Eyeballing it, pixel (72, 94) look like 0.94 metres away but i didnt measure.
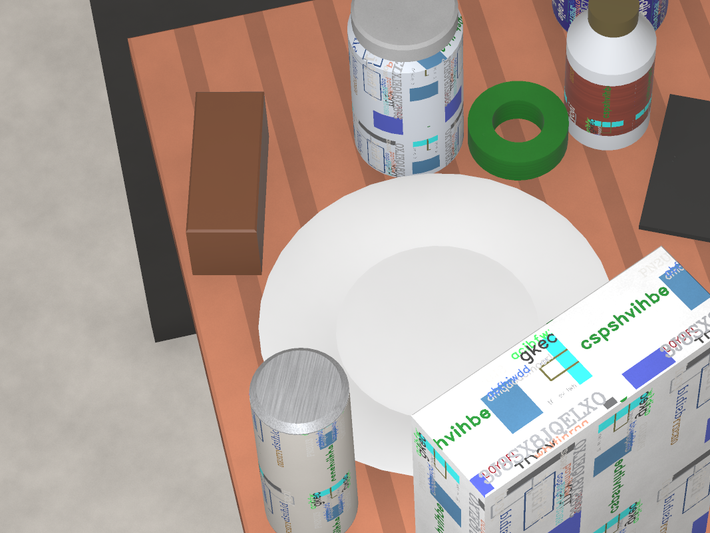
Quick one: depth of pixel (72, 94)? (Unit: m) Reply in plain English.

In camera coordinates, pixel (72, 94) has a depth of 2.72 metres.

